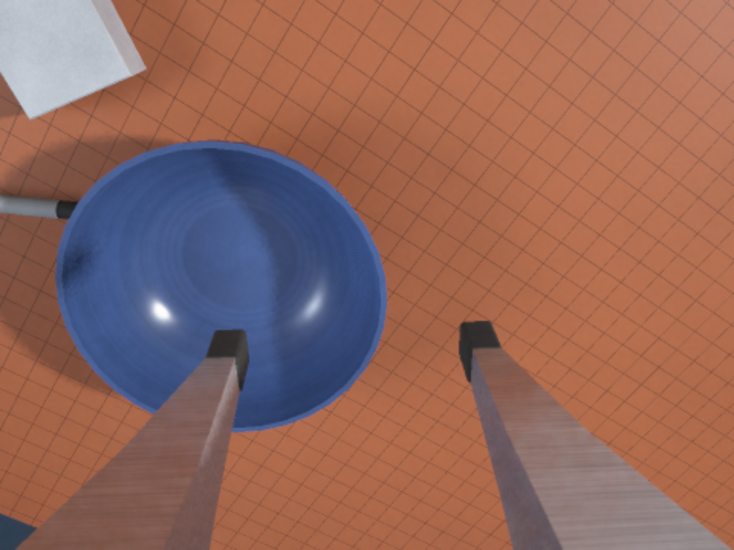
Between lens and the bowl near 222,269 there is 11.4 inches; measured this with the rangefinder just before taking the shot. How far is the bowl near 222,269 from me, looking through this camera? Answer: 11.4 inches
